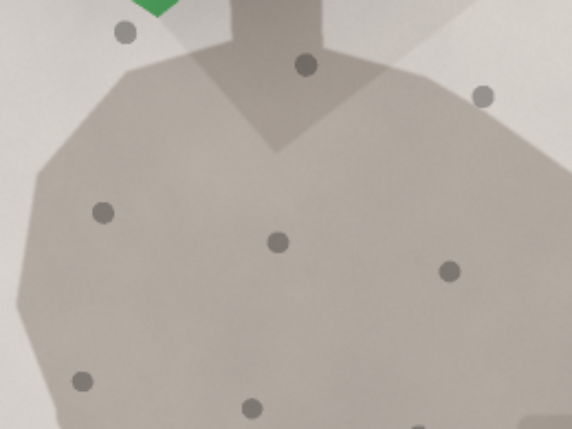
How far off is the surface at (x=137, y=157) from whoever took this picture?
~21 centimetres
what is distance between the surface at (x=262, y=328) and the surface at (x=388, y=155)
~5.1 centimetres
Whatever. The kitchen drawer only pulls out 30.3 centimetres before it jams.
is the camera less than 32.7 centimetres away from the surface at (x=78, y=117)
yep
